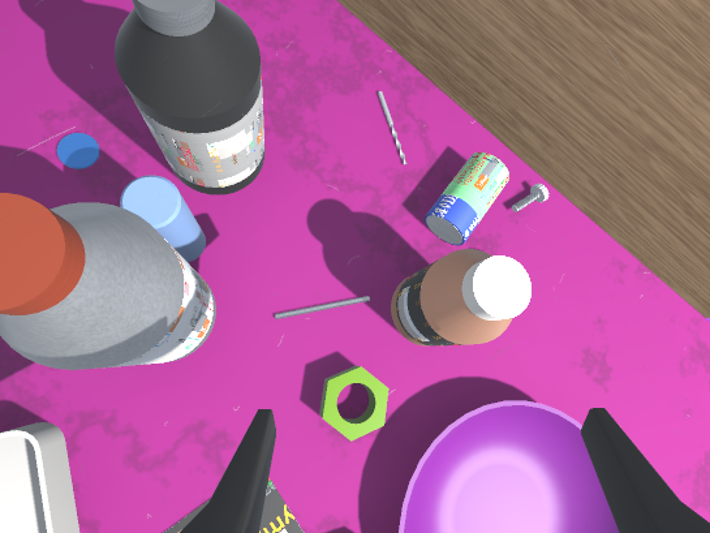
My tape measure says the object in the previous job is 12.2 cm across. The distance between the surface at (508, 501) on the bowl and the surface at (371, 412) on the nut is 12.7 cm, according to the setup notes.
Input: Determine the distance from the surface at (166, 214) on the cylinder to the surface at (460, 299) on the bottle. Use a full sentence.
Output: As the crow flies, the surface at (166, 214) on the cylinder to the surface at (460, 299) on the bottle is 16.3 cm.
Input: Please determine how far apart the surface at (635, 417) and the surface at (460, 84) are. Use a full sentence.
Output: Between the surface at (635, 417) and the surface at (460, 84), the distance is 65 cm.
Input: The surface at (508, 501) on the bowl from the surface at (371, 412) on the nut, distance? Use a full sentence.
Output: Between the surface at (508, 501) on the bowl and the surface at (371, 412) on the nut, the distance is 12.7 cm.
